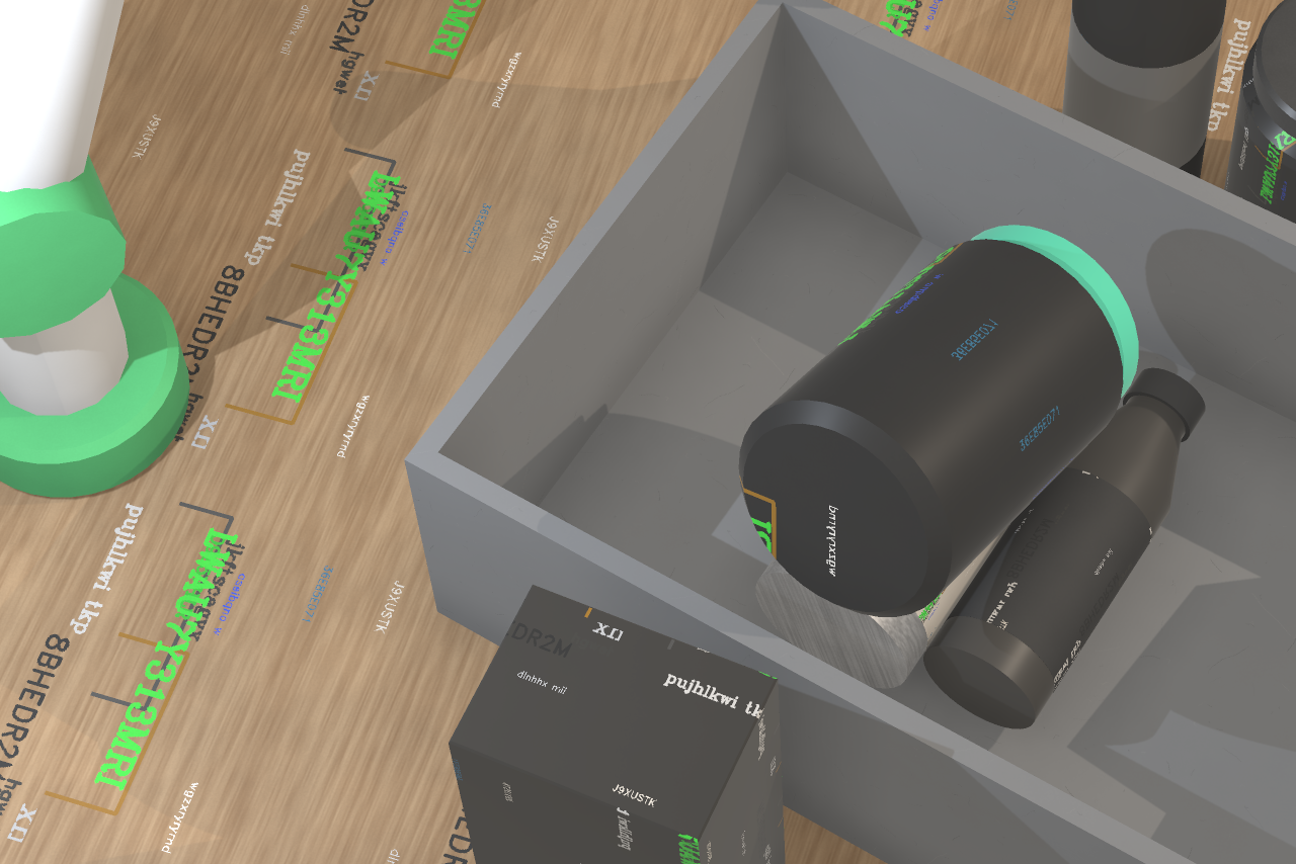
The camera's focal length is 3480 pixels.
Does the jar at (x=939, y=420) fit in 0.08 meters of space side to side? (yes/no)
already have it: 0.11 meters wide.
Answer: No
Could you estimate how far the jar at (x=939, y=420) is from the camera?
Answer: Approx. 1.51 meters
